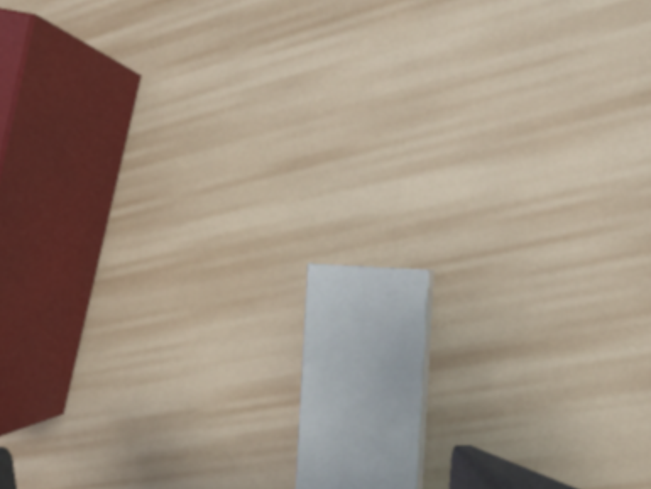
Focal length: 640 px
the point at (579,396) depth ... 0.151 metres
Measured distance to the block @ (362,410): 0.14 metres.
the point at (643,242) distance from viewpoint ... 0.146 metres
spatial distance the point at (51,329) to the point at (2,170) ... 0.048 metres
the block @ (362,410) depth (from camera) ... 0.14 metres
